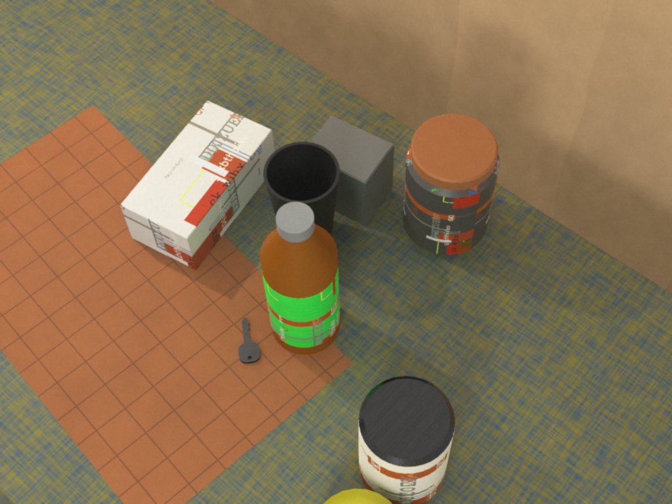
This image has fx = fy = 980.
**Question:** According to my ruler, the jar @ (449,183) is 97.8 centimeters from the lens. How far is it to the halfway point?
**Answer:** That comes to 48.9 centimeters.

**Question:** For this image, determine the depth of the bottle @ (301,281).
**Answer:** The camera is 90.7 centimeters from the bottle @ (301,281).

